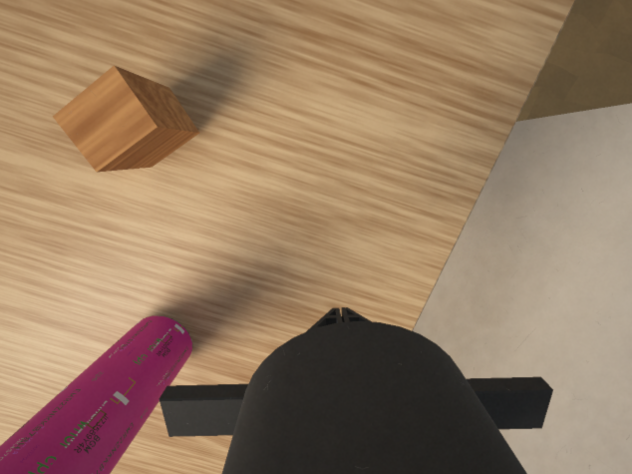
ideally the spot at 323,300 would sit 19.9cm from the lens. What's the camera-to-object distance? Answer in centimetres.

22.9 centimeters, roughly.

